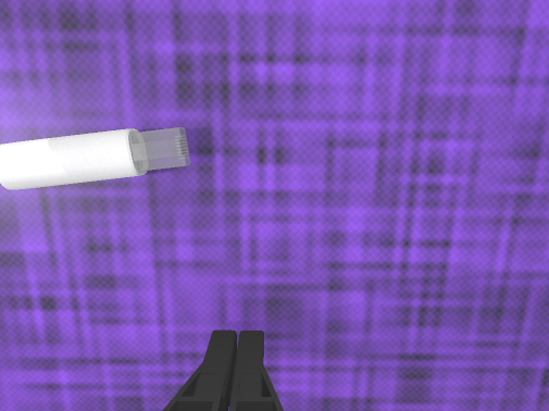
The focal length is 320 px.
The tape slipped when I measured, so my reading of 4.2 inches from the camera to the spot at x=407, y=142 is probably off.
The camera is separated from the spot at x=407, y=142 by 4.3 inches.
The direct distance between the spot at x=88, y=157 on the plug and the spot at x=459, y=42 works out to 4.7 inches.
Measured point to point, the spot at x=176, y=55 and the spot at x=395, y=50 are 2.7 inches apart.
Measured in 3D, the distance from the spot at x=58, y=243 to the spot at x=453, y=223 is 5.5 inches.
